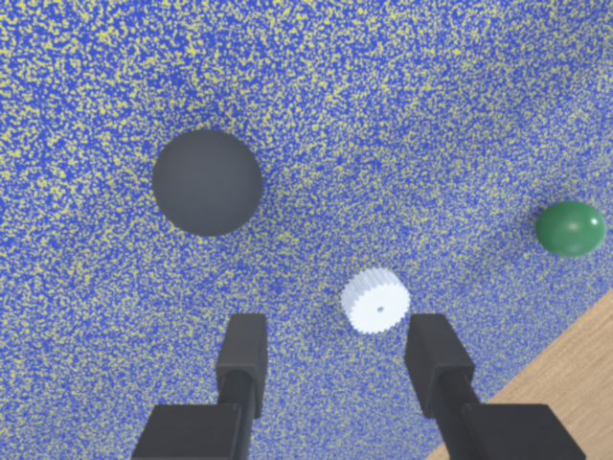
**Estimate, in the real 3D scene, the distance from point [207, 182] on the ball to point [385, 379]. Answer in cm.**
29.7 cm.

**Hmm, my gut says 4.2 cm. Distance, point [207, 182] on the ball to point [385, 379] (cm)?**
29.7 cm.

